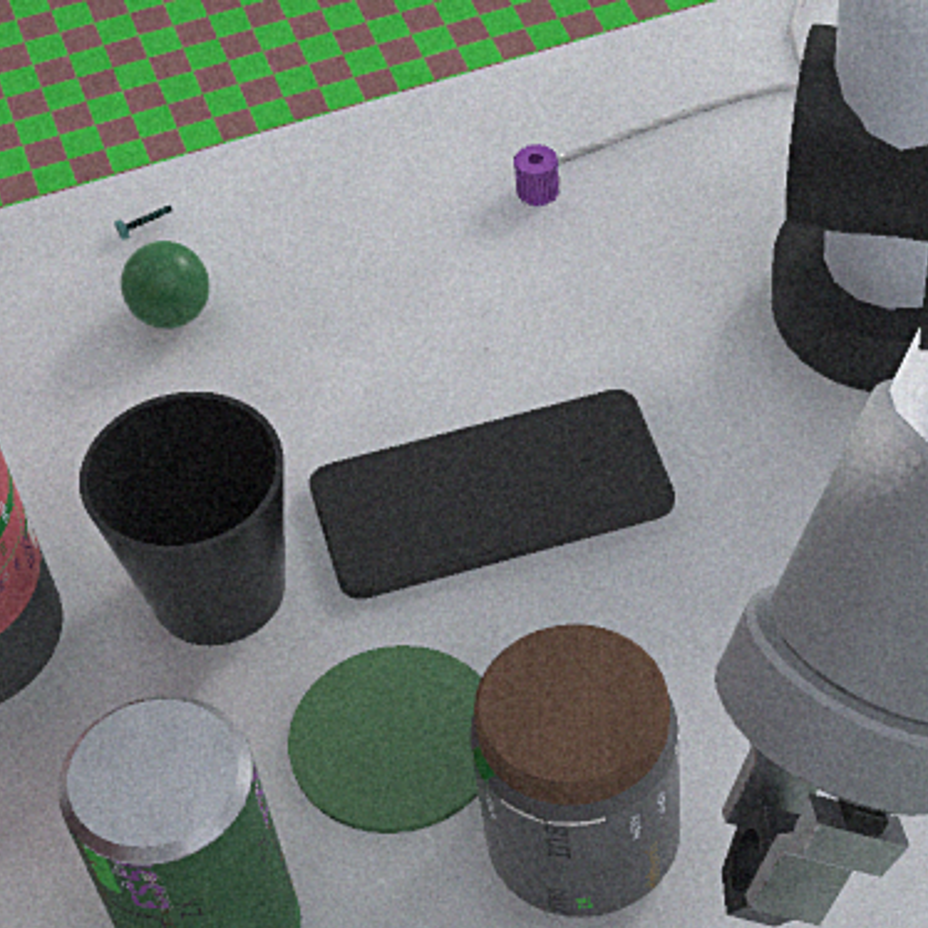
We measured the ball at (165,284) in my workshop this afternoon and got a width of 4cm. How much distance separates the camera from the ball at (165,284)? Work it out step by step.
Real span = 4.0 cm (as stated)
Edges: (122, 285), (209, 285)
Span in pixels = 209 - 122 = 87 px
Focal length ≈ 2300 px
Depth = focal length * real span / span in pixels = 2300 * 4.0 / 87 = 105.7 cm
